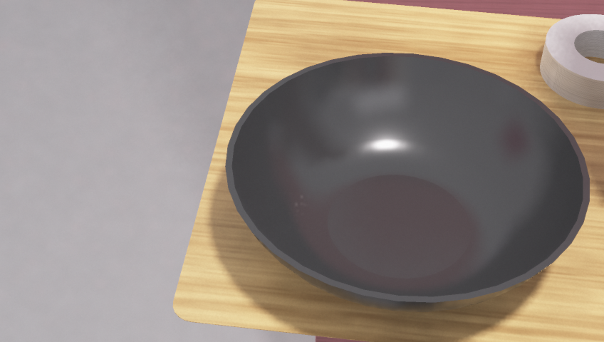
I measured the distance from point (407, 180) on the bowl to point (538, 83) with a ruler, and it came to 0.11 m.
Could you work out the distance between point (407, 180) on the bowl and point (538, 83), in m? 0.11 m
